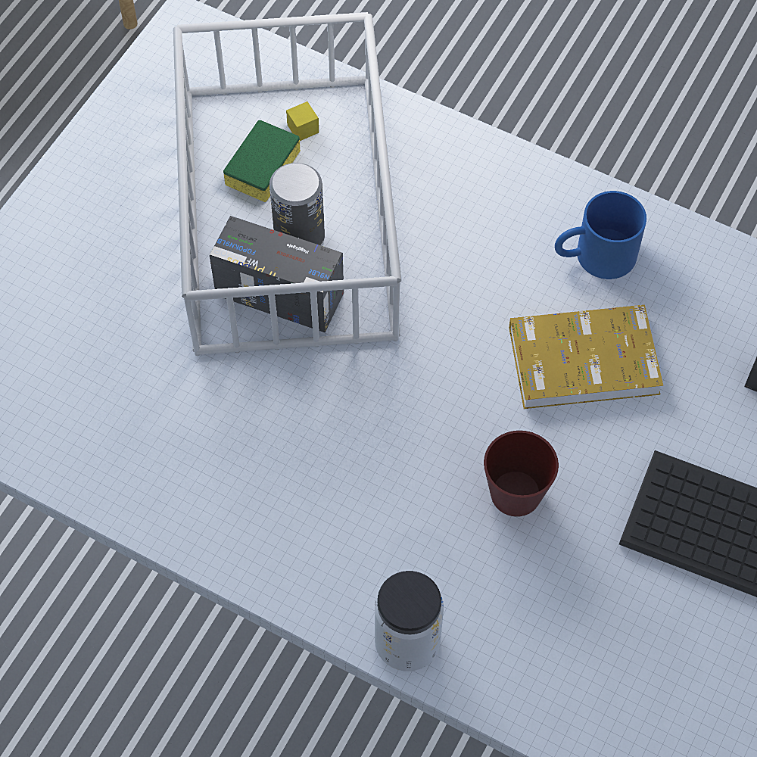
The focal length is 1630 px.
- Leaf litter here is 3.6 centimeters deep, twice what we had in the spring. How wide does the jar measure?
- 7 centimeters
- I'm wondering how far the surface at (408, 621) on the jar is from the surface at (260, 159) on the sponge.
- 72 centimeters
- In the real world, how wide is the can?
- 6 centimeters
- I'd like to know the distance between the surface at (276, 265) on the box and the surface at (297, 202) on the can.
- 8 centimeters
